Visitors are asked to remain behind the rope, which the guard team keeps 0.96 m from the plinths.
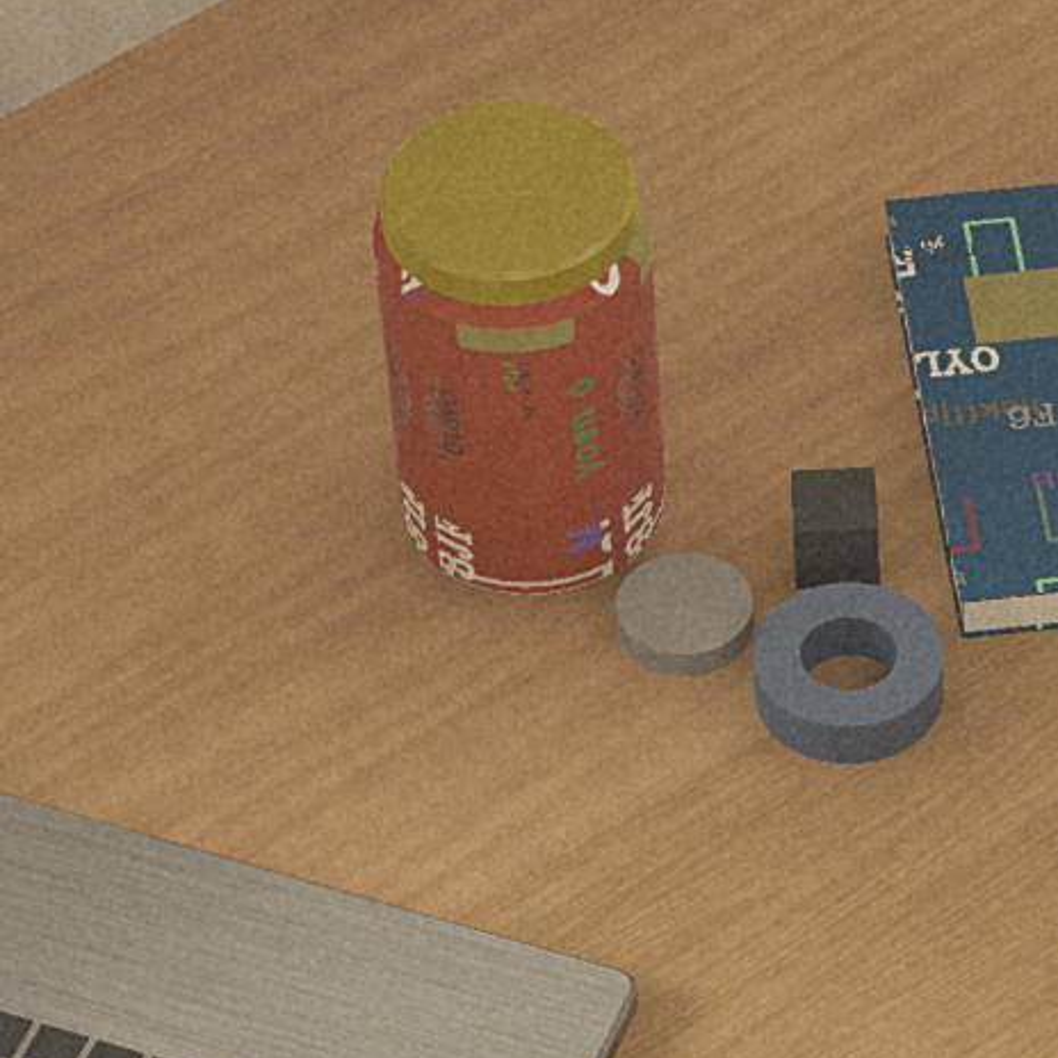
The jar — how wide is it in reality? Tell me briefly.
It measures about 0.09 m.
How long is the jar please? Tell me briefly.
Around 0.17 m long.
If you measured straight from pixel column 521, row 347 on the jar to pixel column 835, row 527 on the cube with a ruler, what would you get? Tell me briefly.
Looks like 0.14 m.
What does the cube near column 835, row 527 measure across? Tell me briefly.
My estimate is 0.03 m.
